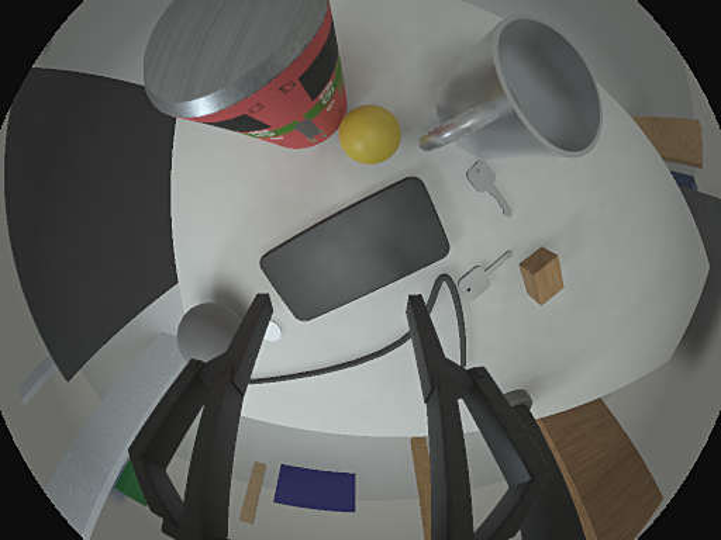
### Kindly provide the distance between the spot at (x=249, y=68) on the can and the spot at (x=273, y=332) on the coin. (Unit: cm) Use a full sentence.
The distance from the spot at (x=249, y=68) on the can to the spot at (x=273, y=332) on the coin is 21.3 centimetres.

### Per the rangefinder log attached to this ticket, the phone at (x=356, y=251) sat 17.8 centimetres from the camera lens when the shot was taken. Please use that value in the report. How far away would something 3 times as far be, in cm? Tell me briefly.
That comes to 53.4 centimetres.

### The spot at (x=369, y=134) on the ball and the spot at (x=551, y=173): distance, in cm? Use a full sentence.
Going straight from the spot at (x=369, y=134) on the ball to the spot at (x=551, y=173) covers 17.3 centimetres.

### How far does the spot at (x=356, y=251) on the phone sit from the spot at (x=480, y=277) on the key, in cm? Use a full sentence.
The vector from the spot at (x=480, y=277) on the key to the spot at (x=356, y=251) on the phone has a length of 11.1 centimetres.

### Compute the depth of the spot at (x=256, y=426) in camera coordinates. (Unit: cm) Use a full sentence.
The spot at (x=256, y=426) has a depth from the camera of 171.3 centimetres.

